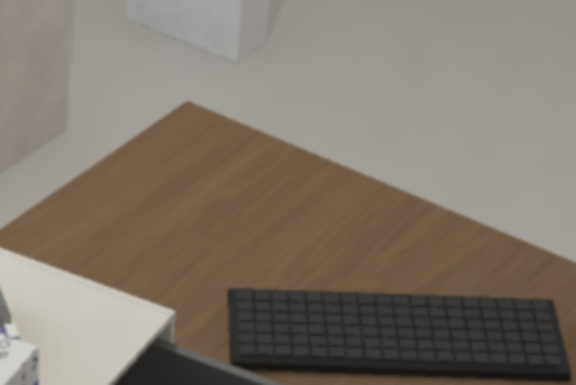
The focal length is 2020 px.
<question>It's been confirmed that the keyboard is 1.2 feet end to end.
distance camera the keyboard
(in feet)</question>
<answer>7.4</answer>
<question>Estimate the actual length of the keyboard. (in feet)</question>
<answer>1.2</answer>
